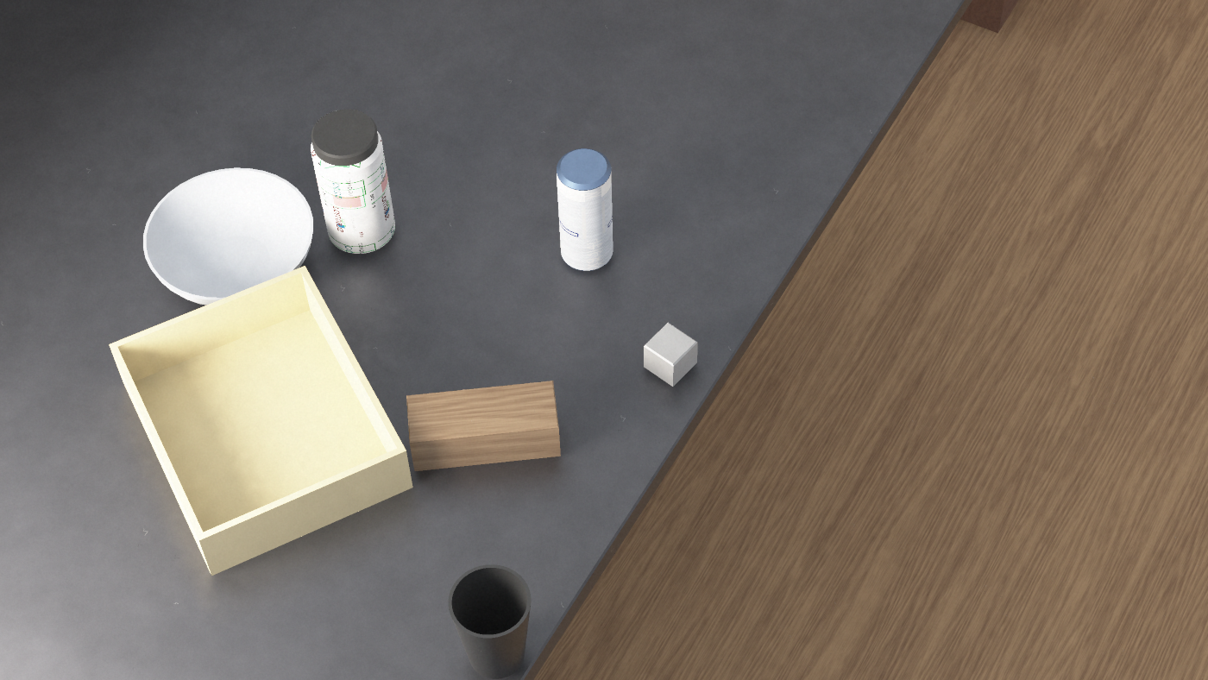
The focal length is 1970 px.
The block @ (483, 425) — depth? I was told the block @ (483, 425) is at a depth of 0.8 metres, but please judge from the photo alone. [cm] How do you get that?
Physical span ≈ 13.7 cm
Endpoints: (409, 433), (557, 418)
Apparent span = sqrt((557 - 409)^2 + (433 - 418)^2) = 149 px
Depth = focal length * physical span / apparent span = 1970 * 13.7 / 149 = 181.1 cm
